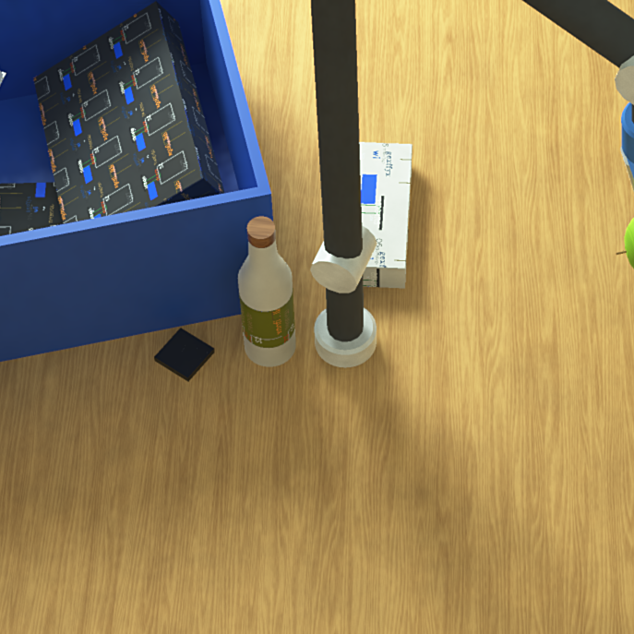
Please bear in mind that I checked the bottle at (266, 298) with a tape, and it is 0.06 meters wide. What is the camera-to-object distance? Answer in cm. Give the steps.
Real size = 6.0 cm (as stated)
Endpoints: (239, 293), (292, 290)
Size in pixels = sqrt((292 - 239)**2 + (293 - 290)**2) = 53 px
Focal length ~ 2060 px
Distance from the camera = focal length * real size / size in pixels = 2060 * 6.0 / 53 = 233.2 cm
